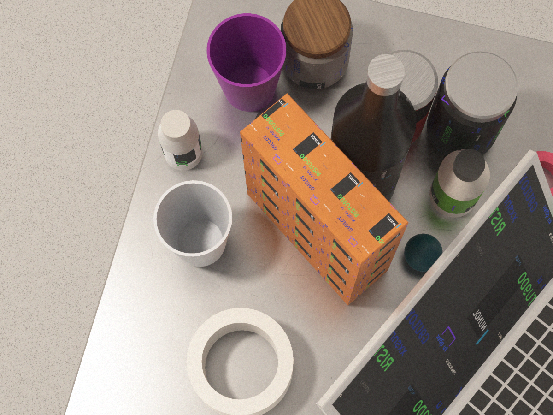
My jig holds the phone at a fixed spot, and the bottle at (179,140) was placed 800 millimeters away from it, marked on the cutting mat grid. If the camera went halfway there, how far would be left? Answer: 400 millimeters
